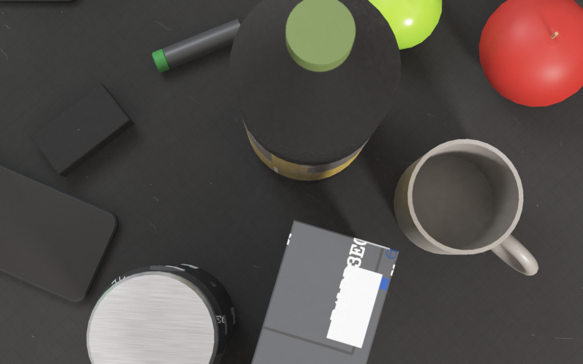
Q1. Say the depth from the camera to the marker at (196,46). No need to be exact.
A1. approx. 0.7 m

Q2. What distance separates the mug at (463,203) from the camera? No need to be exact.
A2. approx. 0.71 m

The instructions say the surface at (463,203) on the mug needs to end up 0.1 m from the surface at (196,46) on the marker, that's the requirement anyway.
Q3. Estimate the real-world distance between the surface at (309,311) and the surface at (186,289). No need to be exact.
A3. approx. 0.1 m

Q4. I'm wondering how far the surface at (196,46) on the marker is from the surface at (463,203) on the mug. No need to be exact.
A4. approx. 0.23 m

